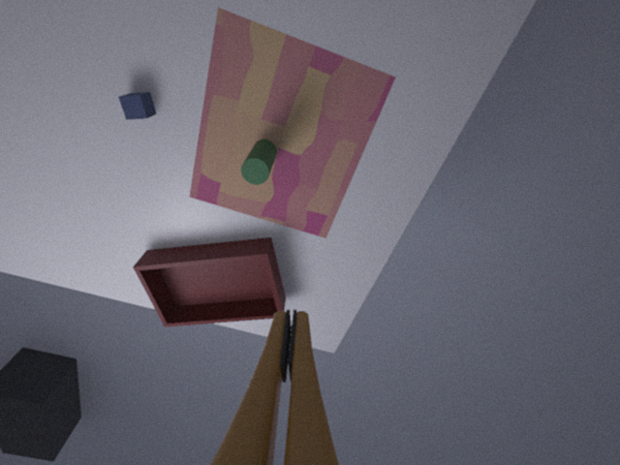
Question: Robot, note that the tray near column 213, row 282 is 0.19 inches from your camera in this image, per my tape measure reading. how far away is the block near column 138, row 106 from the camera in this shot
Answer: 15.8 inches

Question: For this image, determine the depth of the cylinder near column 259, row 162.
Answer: 14.9 inches

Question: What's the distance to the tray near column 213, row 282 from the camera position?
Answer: 0.19 inches can't be right. It looks like about 22.9 inches.

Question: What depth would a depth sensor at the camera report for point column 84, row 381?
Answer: 83 inches

